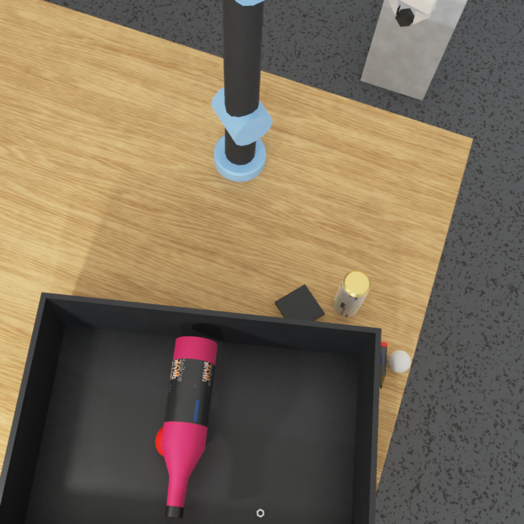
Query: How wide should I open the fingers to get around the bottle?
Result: 0.07 metres
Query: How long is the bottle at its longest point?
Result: 0.3 metres
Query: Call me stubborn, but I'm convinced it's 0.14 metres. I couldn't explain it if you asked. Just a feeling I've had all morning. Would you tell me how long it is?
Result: 0.3 metres
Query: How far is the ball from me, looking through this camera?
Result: 1.37 metres
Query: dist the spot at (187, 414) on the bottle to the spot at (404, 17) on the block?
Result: 0.87 metres
